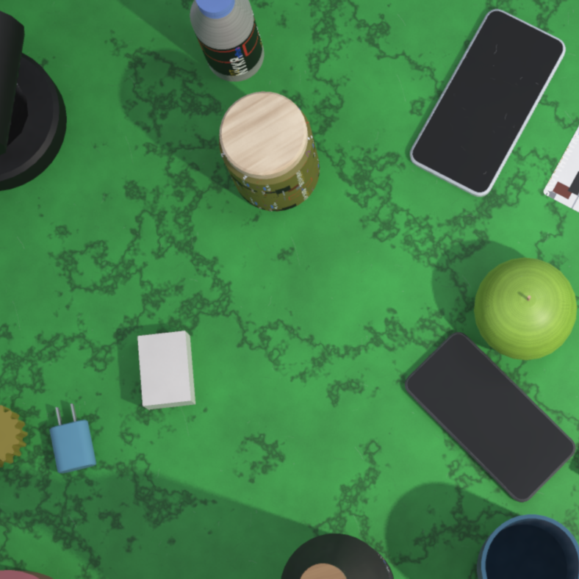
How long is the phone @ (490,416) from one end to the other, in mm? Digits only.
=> 142
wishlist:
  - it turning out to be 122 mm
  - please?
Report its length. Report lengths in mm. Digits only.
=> 142
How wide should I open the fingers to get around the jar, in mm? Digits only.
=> 72
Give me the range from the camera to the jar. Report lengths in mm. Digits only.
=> 1164
